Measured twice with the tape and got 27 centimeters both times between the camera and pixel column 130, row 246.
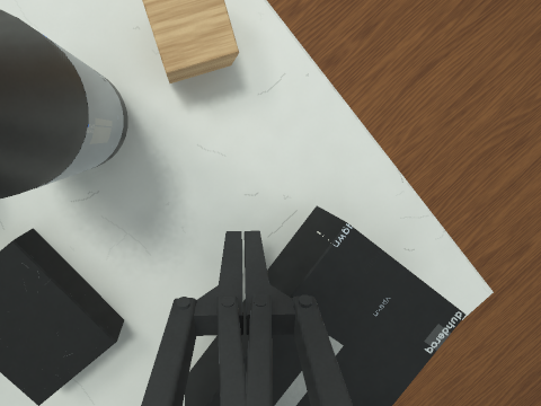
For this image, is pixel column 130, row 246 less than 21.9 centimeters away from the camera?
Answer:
No.
